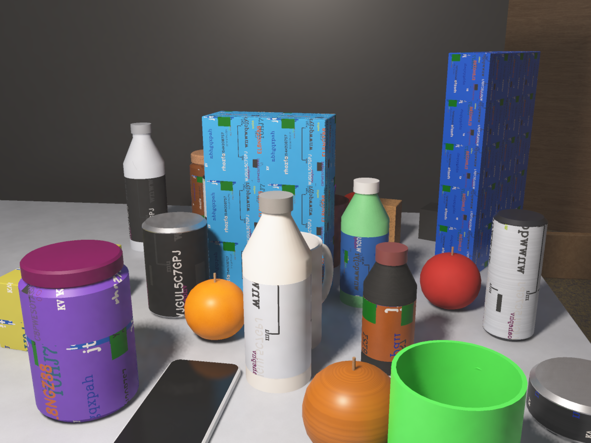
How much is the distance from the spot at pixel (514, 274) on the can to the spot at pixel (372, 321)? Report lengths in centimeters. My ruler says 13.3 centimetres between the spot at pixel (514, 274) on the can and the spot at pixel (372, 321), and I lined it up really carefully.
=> 13.3 centimetres, as you mentioned.
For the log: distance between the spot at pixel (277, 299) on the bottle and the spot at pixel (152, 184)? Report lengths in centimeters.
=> Straight line: 35.5 centimetres.
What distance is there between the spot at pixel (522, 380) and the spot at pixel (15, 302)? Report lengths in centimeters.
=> 39.3 centimetres
